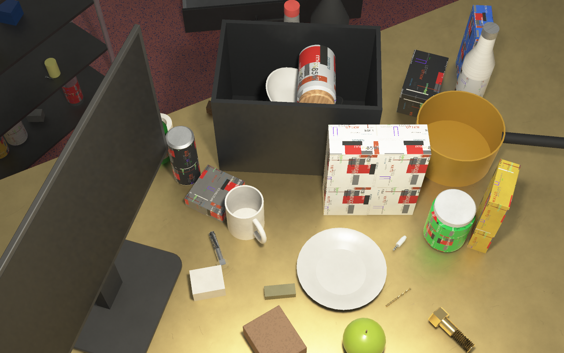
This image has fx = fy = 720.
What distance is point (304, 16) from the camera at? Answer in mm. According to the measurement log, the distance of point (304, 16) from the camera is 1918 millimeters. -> 1918
